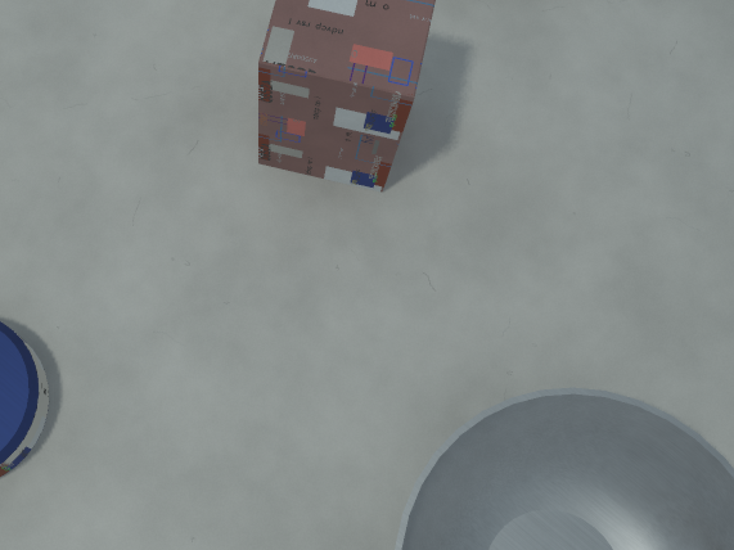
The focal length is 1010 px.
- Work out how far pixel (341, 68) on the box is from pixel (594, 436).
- 222 millimeters
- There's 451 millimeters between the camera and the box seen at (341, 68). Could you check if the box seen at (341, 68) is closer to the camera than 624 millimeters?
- Yes
